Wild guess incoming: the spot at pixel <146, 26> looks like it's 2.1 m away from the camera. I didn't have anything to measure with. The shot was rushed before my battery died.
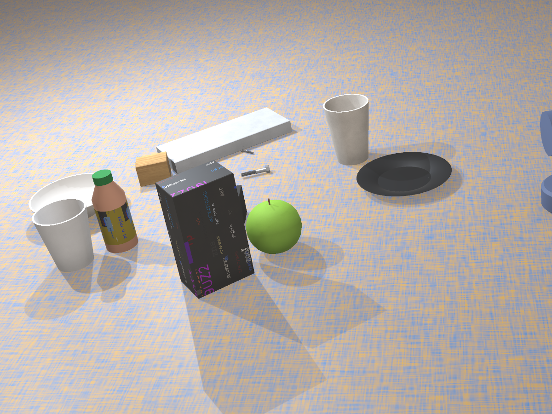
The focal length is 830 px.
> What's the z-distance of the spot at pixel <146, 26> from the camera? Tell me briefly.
The spot at pixel <146, 26> sits 2.49 m from the camera.
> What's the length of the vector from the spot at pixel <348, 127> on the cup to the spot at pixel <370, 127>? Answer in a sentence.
In the real scene, the spot at pixel <348, 127> on the cup and the spot at pixel <370, 127> are separated by 0.18 m, point to point.
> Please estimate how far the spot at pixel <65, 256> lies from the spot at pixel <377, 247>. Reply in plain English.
Straight-line distance, the spot at pixel <65, 256> to the spot at pixel <377, 247>: 0.48 m.
